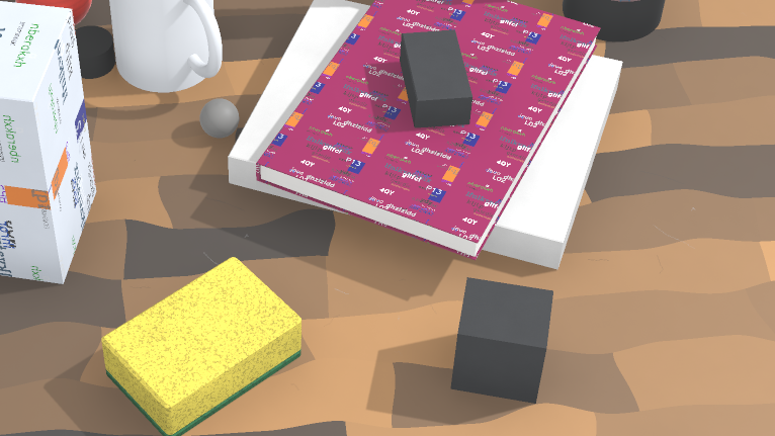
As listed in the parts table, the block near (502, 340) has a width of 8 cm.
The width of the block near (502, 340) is 8 cm.
